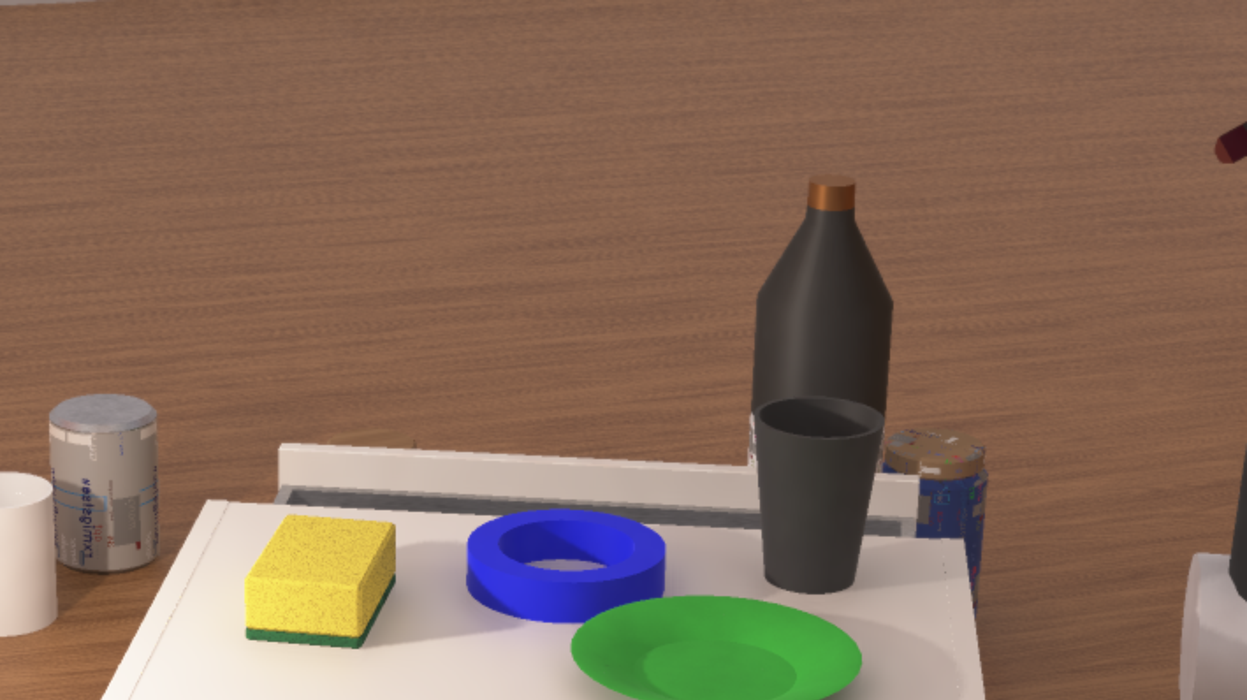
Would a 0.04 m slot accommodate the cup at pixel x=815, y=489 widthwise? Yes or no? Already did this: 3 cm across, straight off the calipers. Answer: yes
